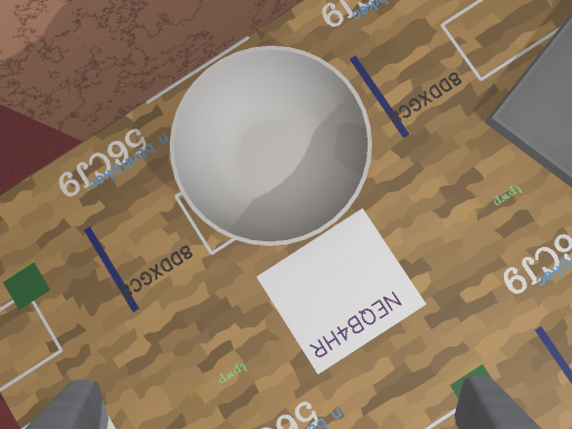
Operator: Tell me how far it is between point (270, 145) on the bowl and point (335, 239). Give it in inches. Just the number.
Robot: 4
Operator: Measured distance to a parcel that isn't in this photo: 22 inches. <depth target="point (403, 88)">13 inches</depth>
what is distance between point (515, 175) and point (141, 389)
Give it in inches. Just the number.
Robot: 14
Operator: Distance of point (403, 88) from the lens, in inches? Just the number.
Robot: 13
